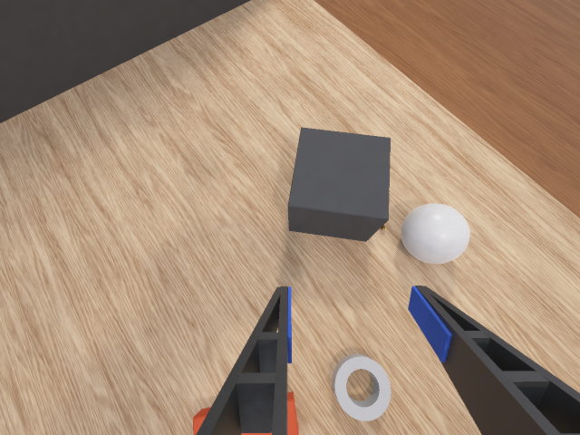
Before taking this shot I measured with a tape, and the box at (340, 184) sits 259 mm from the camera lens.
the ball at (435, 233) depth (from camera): 261 mm.
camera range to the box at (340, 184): 259 mm.
